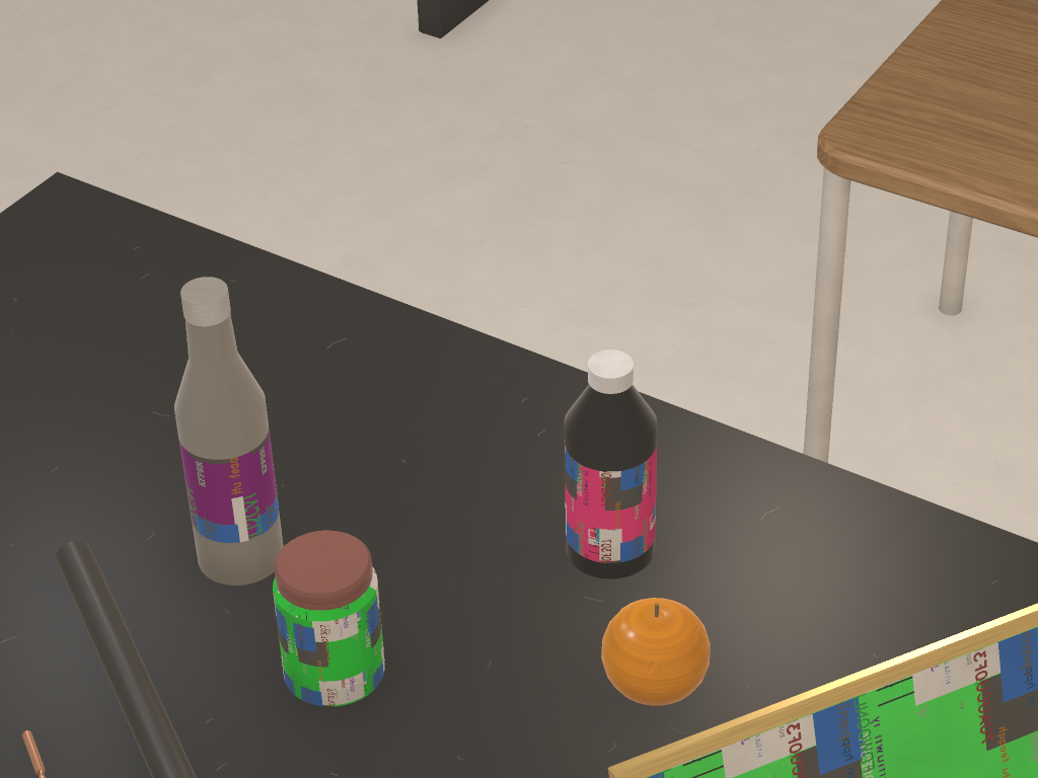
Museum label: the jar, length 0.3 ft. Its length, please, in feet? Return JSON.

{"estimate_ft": 0.3}

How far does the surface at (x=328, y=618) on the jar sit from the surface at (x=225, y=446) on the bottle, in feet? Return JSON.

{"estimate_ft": 0.4}

